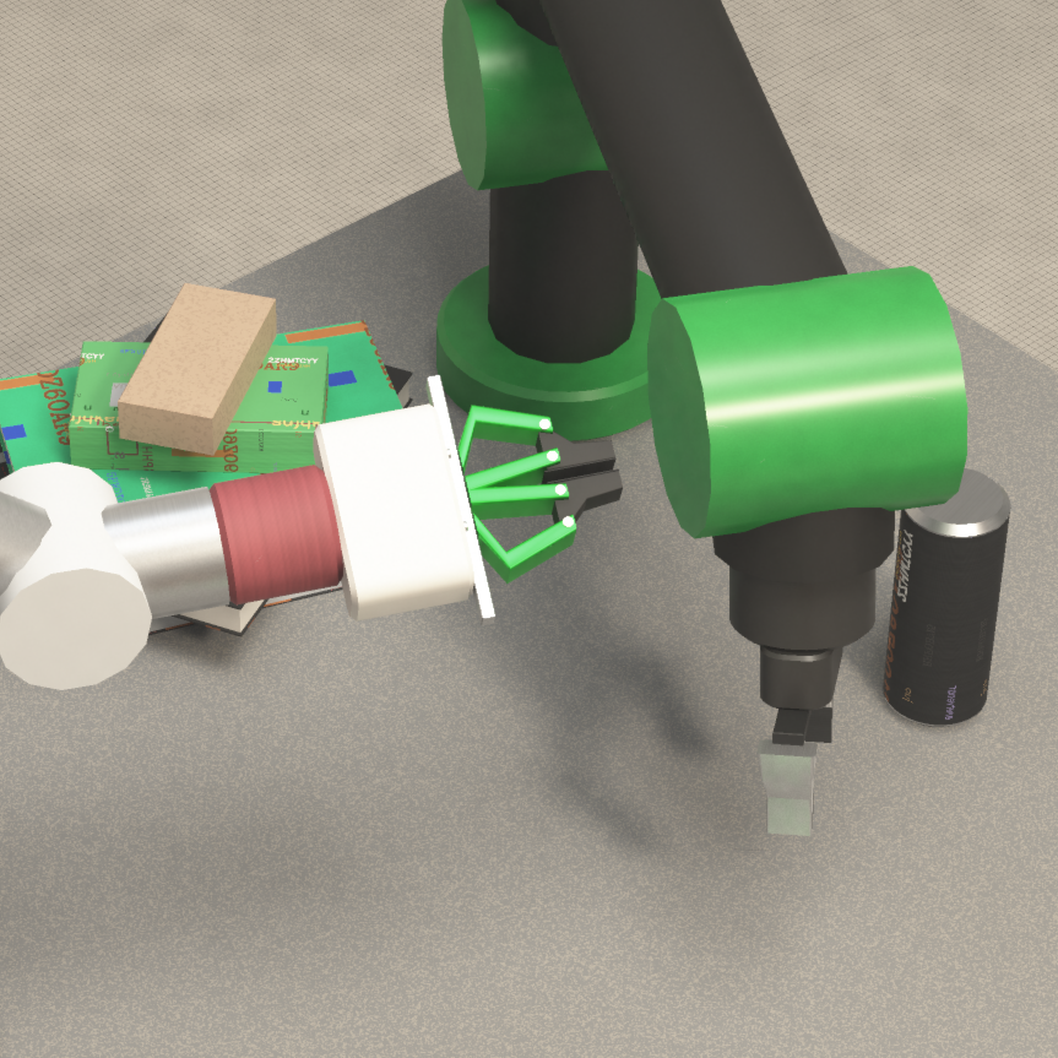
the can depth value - 198 cm
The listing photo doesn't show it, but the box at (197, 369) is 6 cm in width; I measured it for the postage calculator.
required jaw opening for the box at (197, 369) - 6 cm
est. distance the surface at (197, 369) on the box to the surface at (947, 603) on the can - 43 cm
